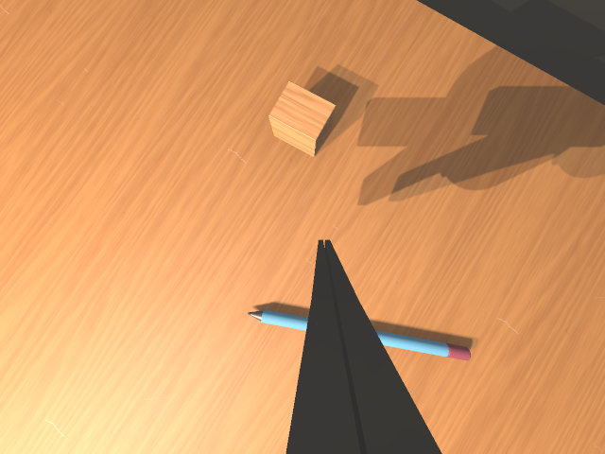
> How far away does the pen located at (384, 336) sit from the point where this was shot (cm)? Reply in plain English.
The z-distance from the camera to the pen located at (384, 336) is 16 cm.
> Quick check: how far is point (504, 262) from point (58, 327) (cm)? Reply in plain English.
Taking depth into account, point (504, 262) and point (58, 327) are 30.4 cm apart.
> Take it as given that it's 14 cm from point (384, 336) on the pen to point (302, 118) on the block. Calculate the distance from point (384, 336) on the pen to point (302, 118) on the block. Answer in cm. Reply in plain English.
Going straight from point (384, 336) on the pen to point (302, 118) on the block covers 14 cm.
